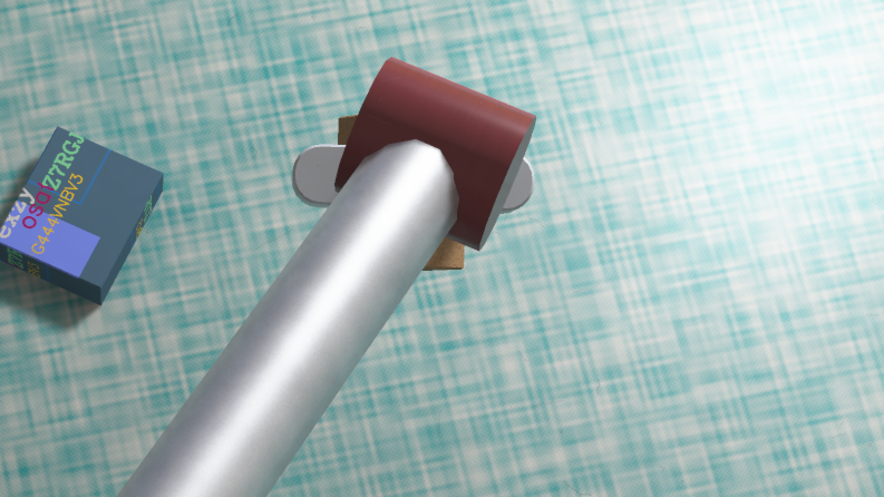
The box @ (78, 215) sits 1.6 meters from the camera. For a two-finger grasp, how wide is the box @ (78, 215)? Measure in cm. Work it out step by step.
Distance = 160.0 cm (from the question)
Edges: (24, 186), (133, 244)
Span in pixels = √((133 − 24)² + (244 − 186)²) = 123 px
Focal length ≈ 3050 px
Actual span = distance × span in pixels / focal length = 160.0 × 123 / 3050 = 6.5 cm
